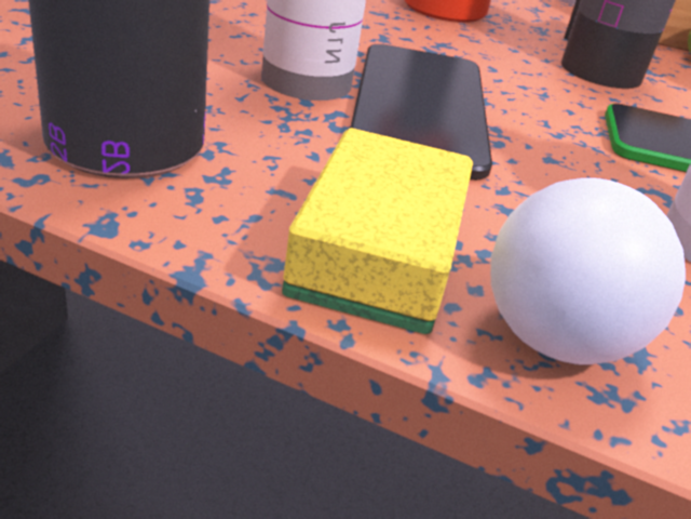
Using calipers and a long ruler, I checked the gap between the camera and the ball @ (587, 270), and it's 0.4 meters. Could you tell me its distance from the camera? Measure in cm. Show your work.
Distance ≈ 40.0 cm (from the question)
Answer: 40.0 cm
